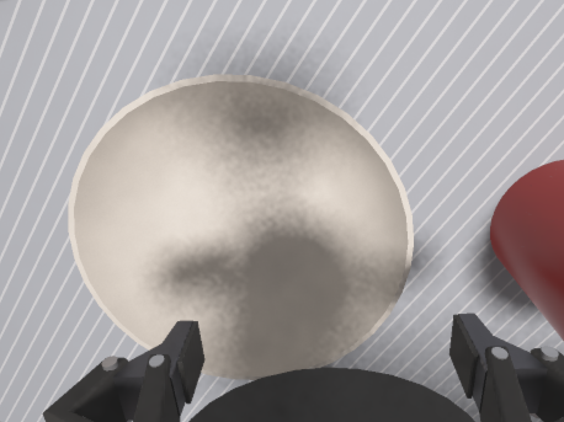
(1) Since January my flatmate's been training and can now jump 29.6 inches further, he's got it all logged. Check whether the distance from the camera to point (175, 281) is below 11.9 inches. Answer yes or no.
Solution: yes
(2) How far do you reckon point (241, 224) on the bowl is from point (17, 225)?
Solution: 5.7 inches
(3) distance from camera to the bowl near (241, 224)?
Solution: 9.8 inches
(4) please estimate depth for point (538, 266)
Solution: 7.4 inches
